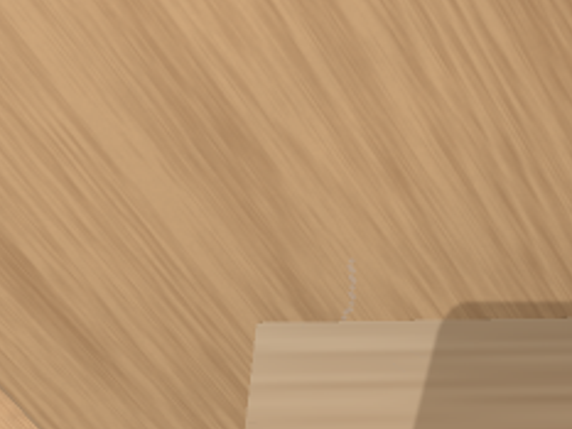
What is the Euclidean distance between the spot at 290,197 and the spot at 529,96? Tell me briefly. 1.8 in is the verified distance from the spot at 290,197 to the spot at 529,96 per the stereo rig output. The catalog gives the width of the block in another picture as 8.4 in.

According to the information above, 1.8 in.

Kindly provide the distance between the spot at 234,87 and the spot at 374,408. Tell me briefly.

2.4 in

